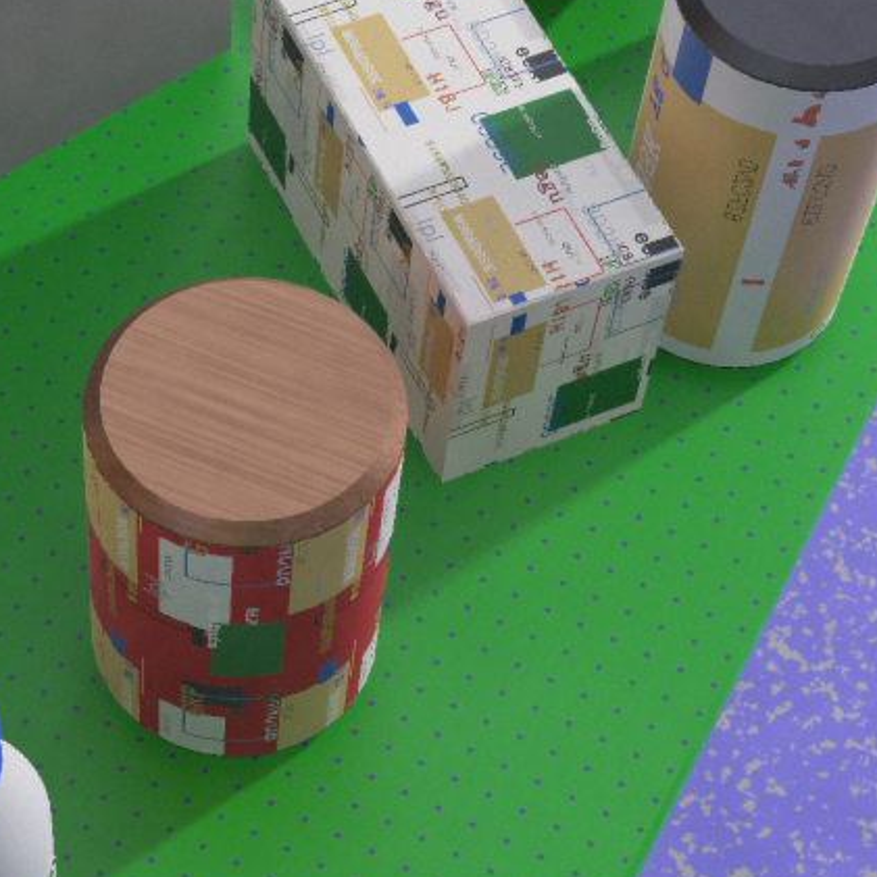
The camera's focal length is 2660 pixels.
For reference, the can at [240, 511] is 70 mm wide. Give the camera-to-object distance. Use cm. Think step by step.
Physical size = 7.0 cm (as stated)
Edge pixels: (88, 517), (392, 517)
Size in pixels = 392 − 88 = 304 px
Distance from the camera = focal length × physical size / size in pixels = 2660 × 7.0 / 304 = 61.2 cm
